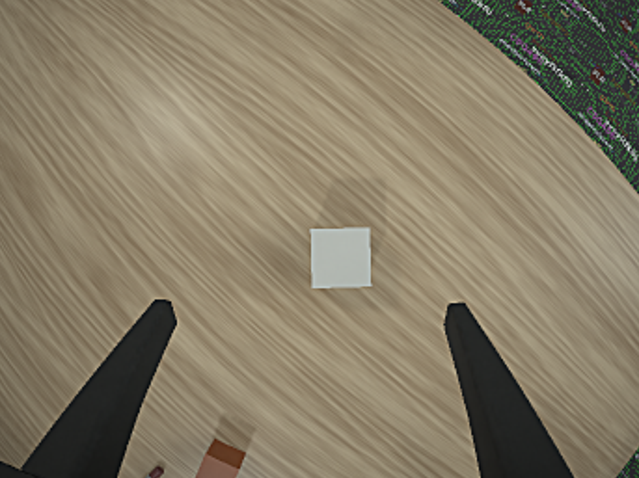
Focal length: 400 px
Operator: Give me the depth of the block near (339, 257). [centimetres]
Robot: 22.7 cm
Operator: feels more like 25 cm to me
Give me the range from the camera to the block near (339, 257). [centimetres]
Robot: 22.7 cm
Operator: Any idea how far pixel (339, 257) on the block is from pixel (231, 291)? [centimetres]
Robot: 8.2 cm
